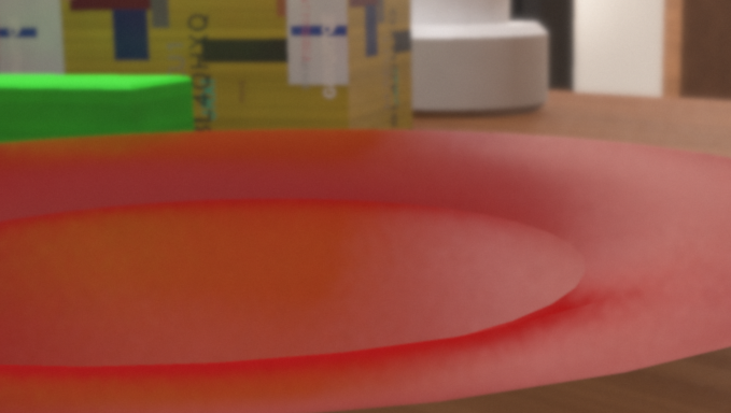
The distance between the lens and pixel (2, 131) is 0.341 m.
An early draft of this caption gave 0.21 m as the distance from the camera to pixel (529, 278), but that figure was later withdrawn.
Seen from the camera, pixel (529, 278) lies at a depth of 0.198 m.
